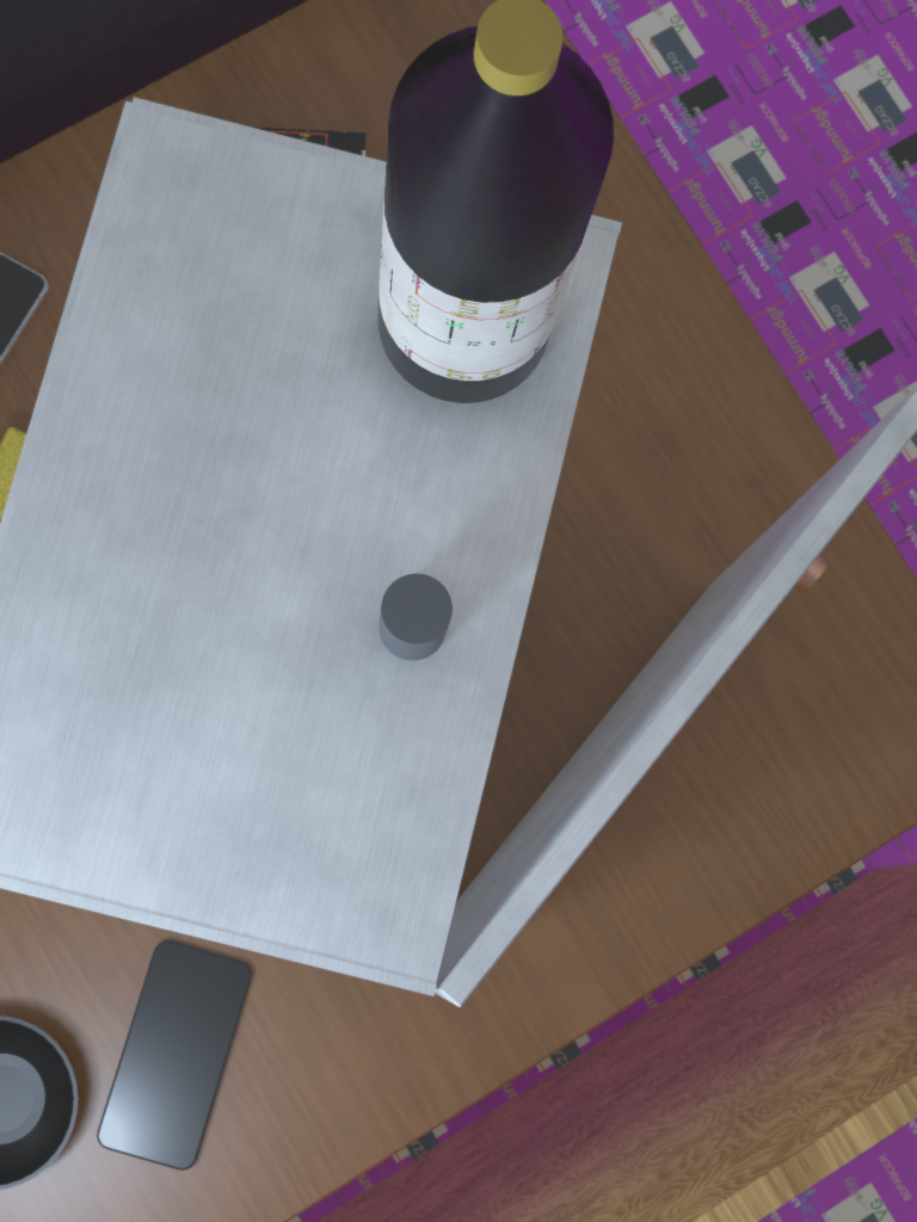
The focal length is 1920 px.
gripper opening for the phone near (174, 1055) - 7.7 cm.
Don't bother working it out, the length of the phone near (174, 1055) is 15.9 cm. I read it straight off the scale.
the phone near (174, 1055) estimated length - 15.9 cm.
